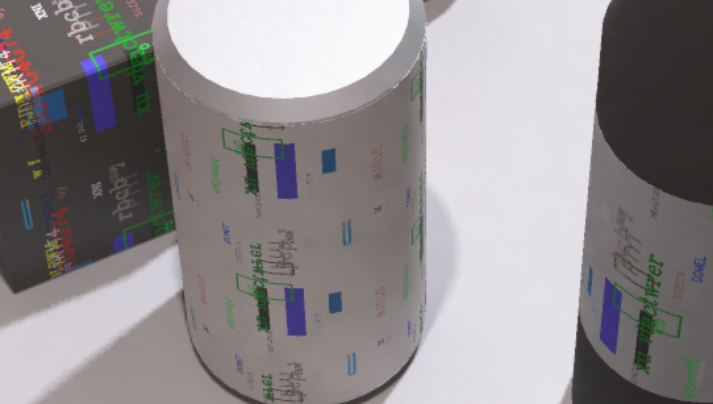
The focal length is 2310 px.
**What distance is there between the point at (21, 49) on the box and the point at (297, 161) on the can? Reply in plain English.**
A string stretched from the point at (21, 49) on the box to the point at (297, 161) on the can would measure 10.4 cm.

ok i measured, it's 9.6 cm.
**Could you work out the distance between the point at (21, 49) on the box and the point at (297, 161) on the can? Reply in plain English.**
A straight line from the point at (21, 49) on the box to the point at (297, 161) on the can would be 9.6 cm long.

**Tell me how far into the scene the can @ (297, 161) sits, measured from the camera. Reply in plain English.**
The camera sees the can @ (297, 161) at a depth of 50.1 cm.

